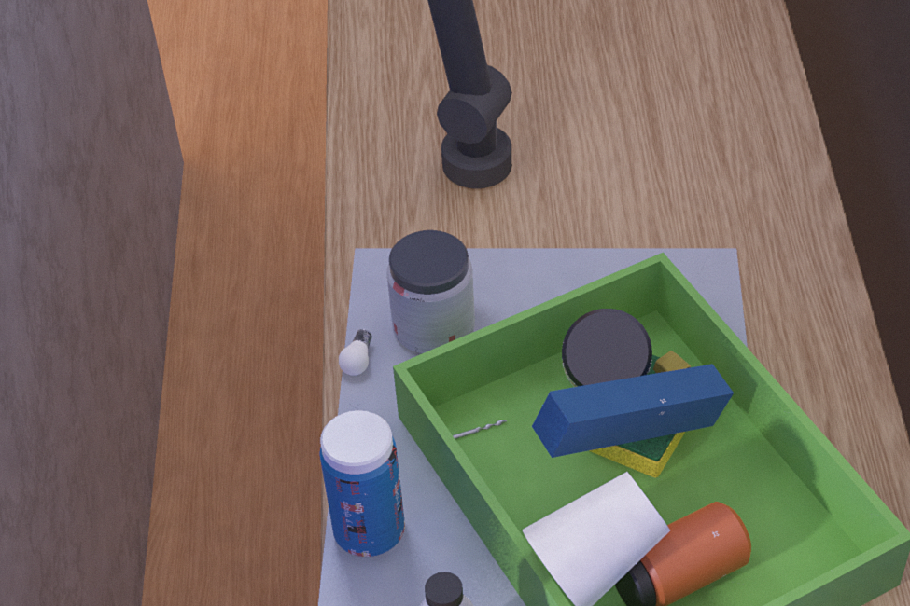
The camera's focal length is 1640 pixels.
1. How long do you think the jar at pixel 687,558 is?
Roughly 0.4 feet.
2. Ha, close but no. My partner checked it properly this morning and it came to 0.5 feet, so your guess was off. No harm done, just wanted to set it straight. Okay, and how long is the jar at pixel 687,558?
It's 0.5 feet long.
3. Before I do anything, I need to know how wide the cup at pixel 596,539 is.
0.4 feet wide.
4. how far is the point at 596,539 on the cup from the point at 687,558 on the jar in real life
0.4 feet
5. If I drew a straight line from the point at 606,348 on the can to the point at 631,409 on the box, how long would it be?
Straight line: 0.4 feet.
